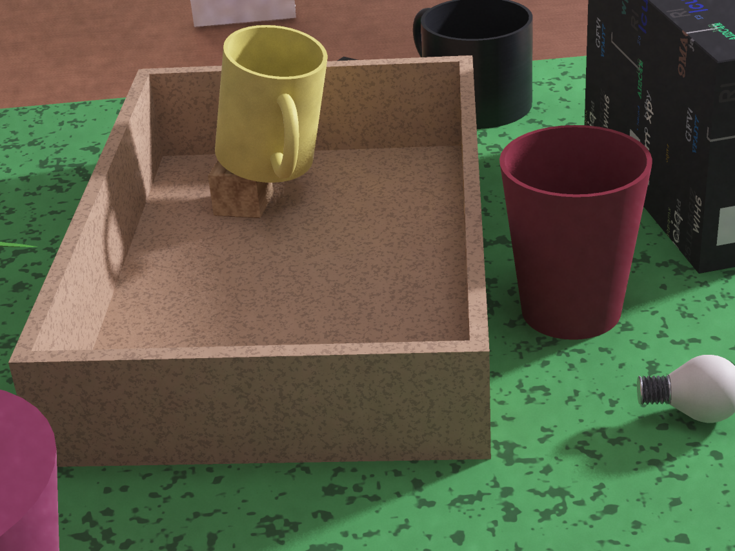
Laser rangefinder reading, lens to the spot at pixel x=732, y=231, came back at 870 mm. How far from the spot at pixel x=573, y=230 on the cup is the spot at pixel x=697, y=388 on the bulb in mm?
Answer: 115
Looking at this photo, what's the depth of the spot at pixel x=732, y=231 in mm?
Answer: 870
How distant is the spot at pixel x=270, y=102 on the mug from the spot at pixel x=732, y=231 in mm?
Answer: 321
